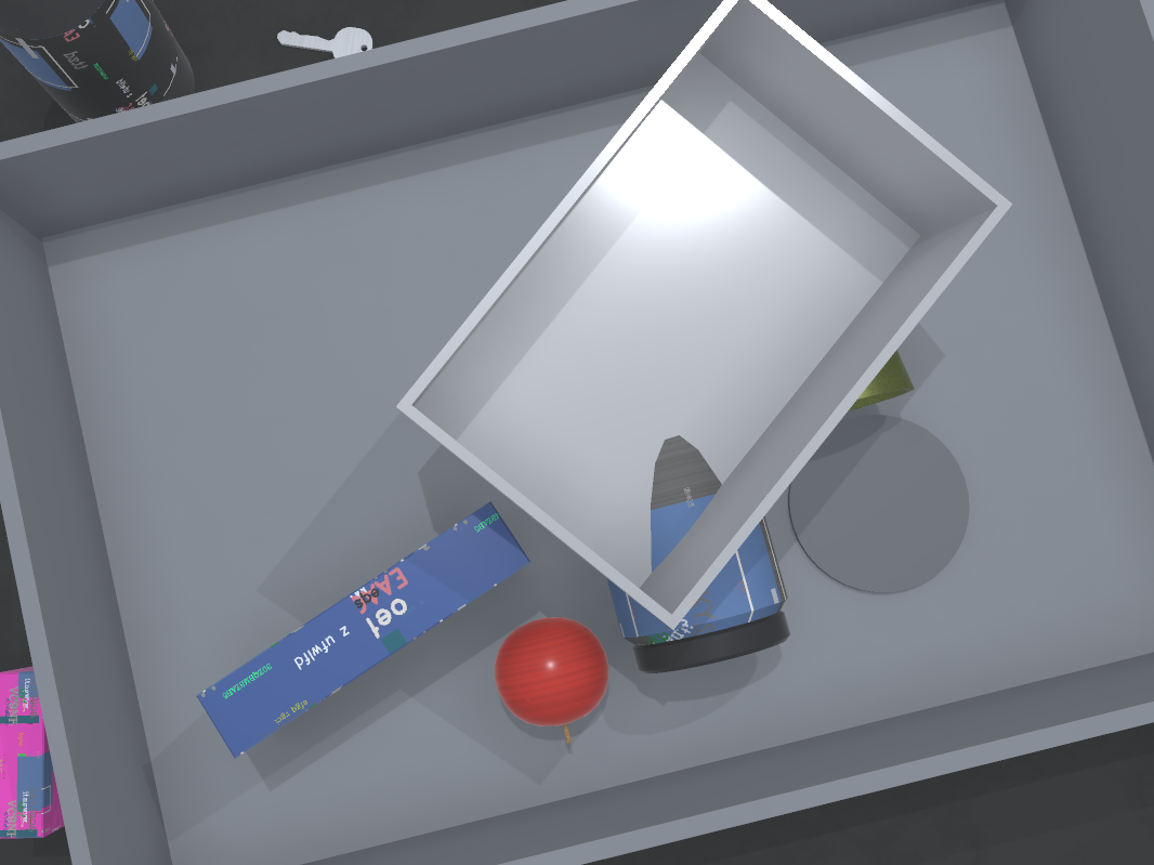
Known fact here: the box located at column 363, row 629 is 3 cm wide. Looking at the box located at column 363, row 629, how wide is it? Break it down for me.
Physical size: about 3.0 cm (your figure)
There's nothing to calculate: the width is 3.0 cm.
